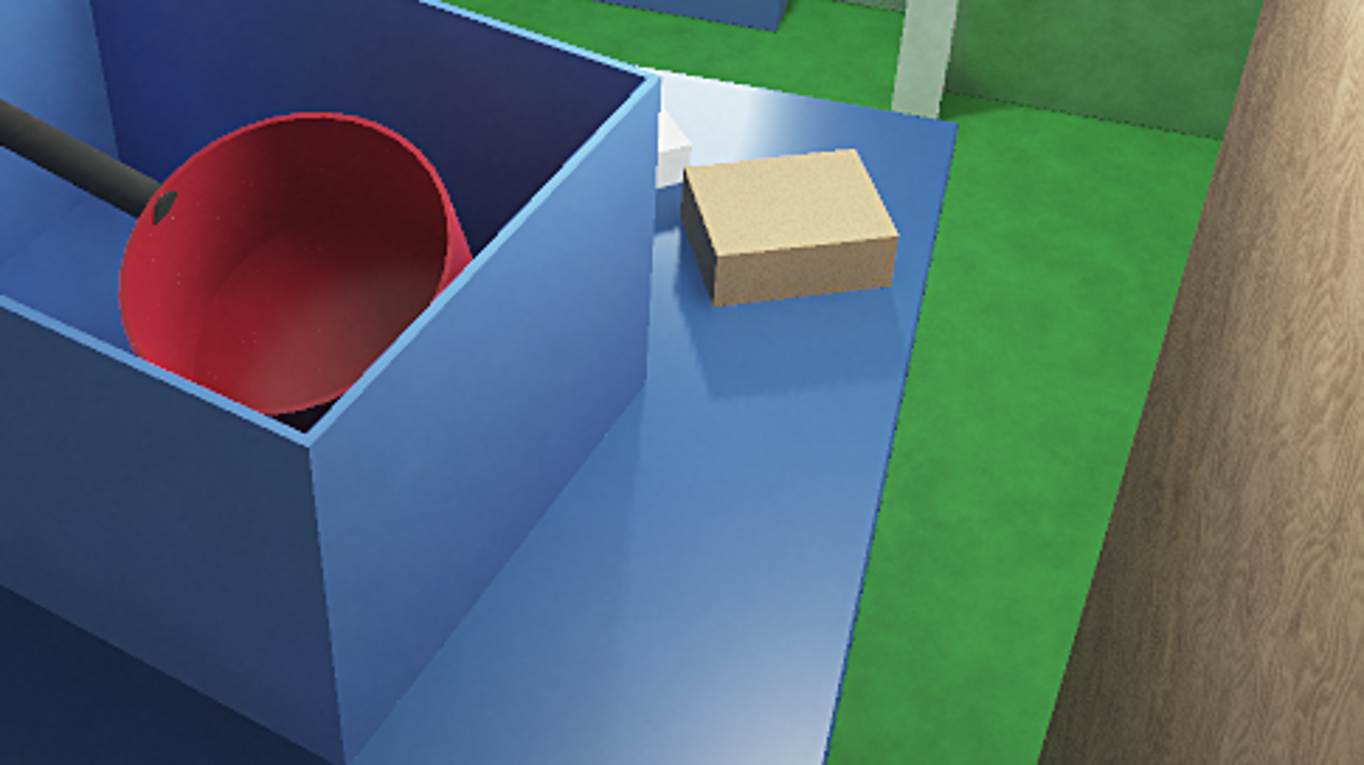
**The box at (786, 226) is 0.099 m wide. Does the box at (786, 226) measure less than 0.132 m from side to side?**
yes

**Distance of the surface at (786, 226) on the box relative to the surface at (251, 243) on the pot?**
0.262 m

